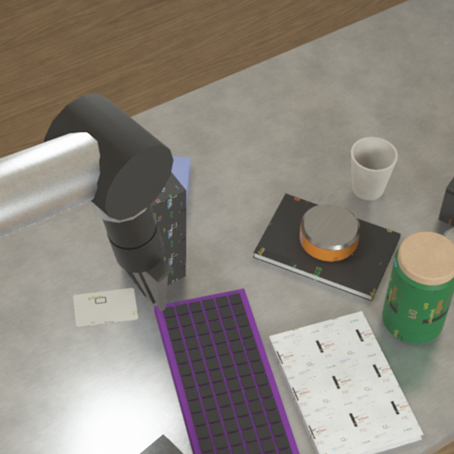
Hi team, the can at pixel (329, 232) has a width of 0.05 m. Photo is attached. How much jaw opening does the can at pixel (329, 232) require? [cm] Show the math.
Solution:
Physical span = 5.0 cm (as stated)
There's nothing to calculate: the width is 5.0 cm.
